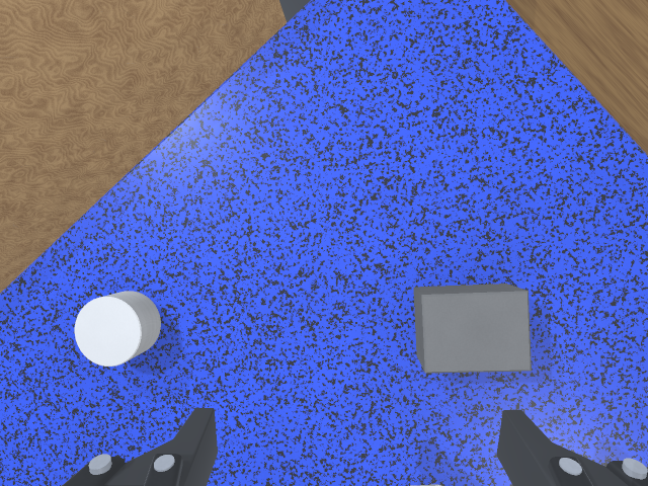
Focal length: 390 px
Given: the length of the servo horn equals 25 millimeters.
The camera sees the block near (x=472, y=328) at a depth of 188 millimeters.
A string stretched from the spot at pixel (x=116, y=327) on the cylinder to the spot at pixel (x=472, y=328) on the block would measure 186 millimeters.
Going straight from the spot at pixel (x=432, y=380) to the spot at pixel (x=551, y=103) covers 165 millimeters.
